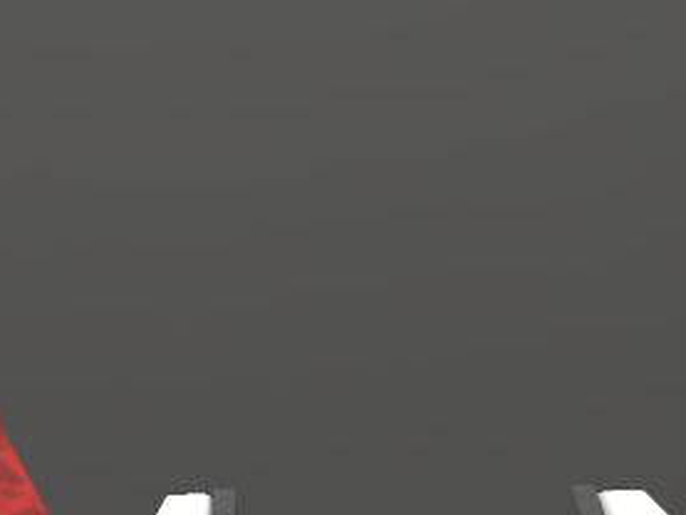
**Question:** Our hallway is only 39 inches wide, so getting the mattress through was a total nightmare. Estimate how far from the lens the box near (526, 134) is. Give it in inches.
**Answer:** 4.2 inches

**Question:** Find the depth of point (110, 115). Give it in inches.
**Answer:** 4.1 inches

